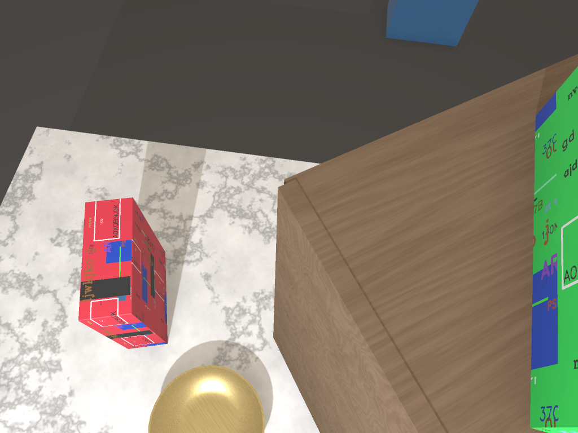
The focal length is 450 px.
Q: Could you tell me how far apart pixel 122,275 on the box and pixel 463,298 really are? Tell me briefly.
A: approx 42.8 cm
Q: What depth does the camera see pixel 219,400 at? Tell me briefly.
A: That's 68.5 cm.
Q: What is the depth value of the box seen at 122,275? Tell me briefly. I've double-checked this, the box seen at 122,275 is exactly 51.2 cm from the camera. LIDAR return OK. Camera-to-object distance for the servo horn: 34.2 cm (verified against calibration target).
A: Using the given value, 51.2 cm.
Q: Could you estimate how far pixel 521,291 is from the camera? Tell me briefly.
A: It's 23.6 cm away.
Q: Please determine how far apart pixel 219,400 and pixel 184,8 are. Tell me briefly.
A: It comes to 174.9 cm.
